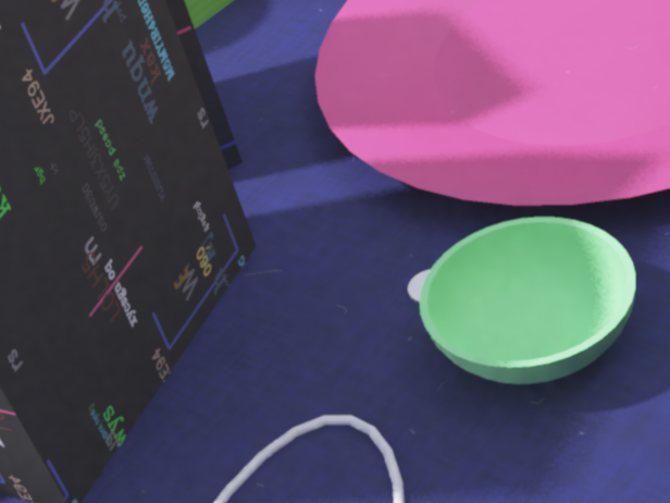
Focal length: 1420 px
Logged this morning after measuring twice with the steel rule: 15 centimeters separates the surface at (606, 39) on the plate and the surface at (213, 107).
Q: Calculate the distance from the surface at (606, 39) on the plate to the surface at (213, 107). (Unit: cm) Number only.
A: 15
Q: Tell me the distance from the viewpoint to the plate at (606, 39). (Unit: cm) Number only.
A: 54.1
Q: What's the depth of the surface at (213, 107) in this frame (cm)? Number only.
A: 52.6
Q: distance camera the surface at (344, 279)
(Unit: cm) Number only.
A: 48.1
